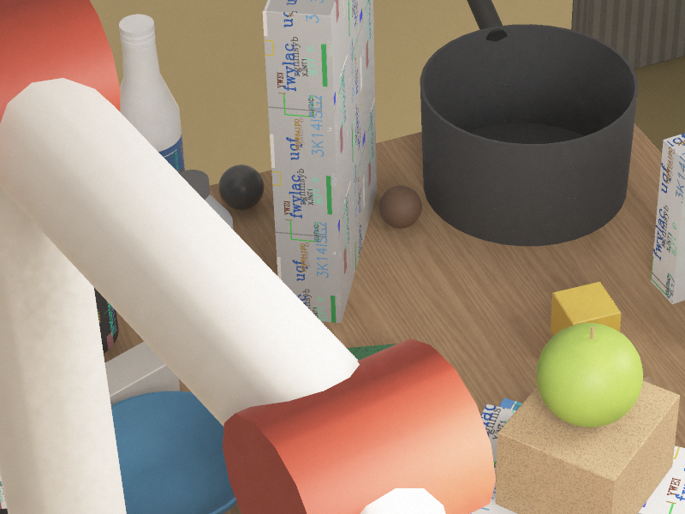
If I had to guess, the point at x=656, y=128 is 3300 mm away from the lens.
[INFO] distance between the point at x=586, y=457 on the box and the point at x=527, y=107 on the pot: 617 mm.
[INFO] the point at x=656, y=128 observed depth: 3265 mm.
